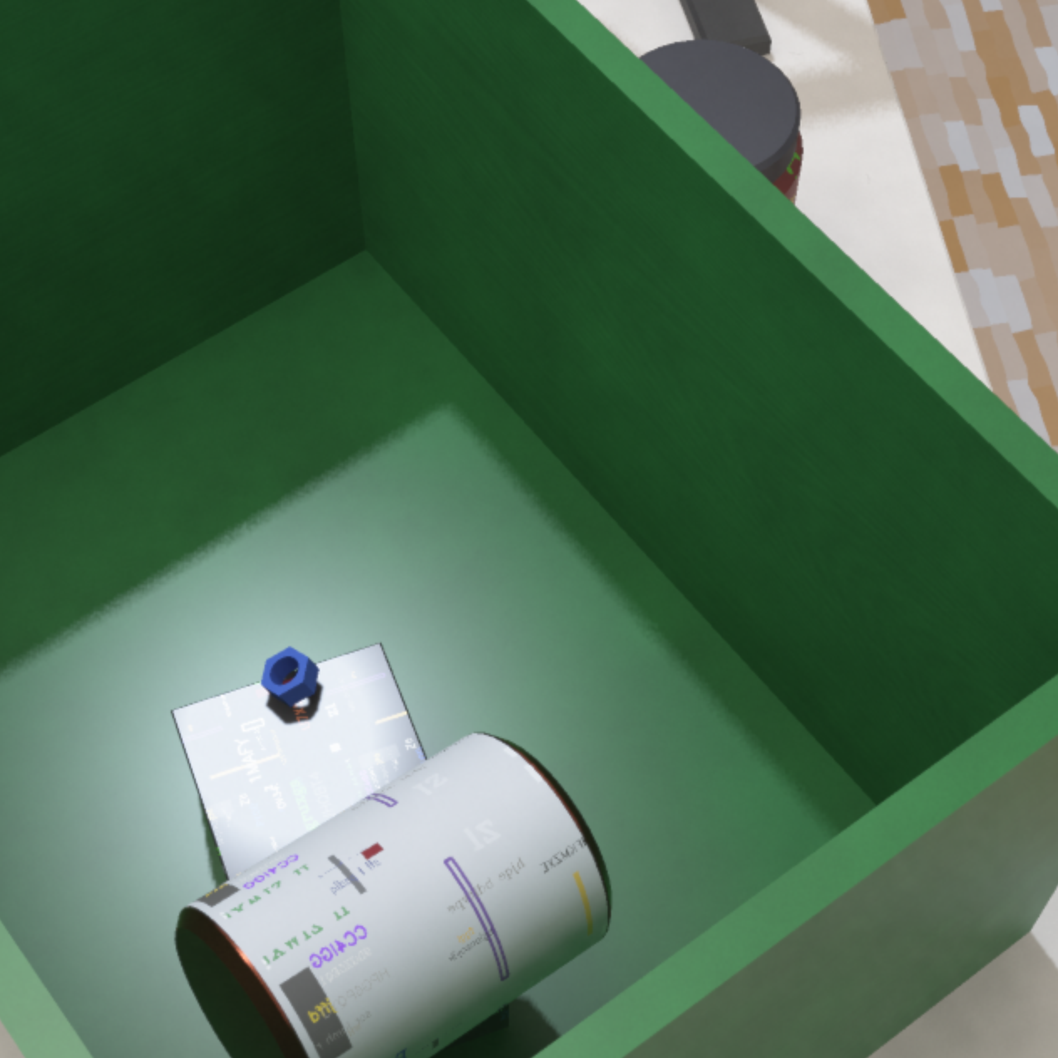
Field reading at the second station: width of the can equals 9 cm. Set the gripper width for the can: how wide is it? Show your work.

Physical size: about 9.0 cm (as stated)
So the width is 9.0 cm.
